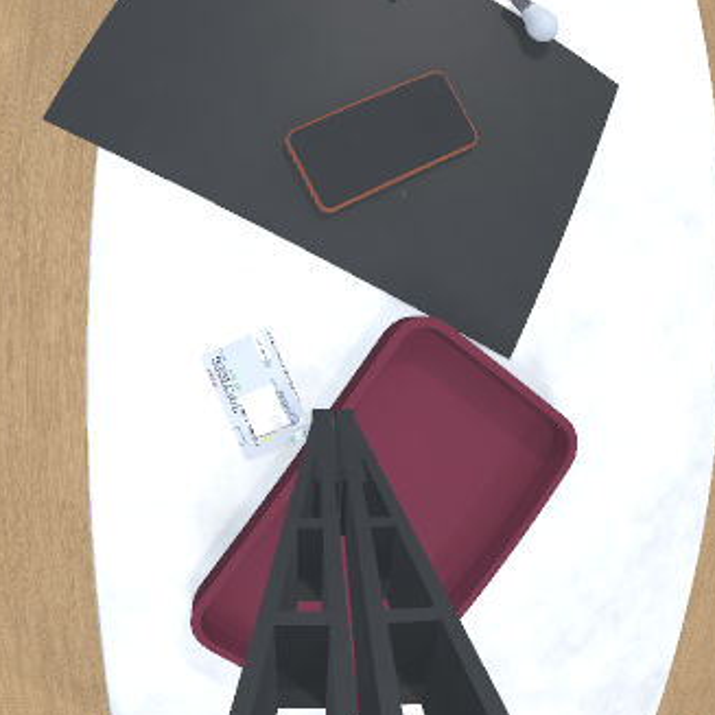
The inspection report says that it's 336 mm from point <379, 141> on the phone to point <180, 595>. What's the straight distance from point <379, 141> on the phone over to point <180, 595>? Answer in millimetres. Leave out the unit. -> 336
